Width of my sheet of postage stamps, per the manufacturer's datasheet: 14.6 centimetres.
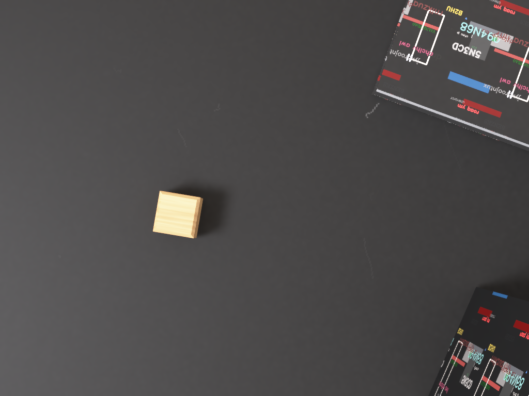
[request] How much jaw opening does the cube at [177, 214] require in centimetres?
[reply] 2.1
